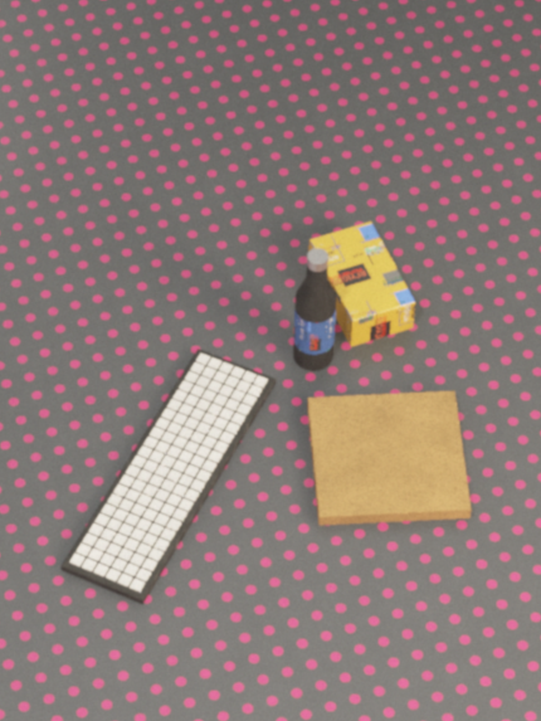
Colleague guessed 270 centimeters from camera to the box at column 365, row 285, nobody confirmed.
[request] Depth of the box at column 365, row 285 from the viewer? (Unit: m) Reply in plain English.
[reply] That's 4.03 meters.
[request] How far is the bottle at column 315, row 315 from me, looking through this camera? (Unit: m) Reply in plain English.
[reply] Around 3.91 meters.
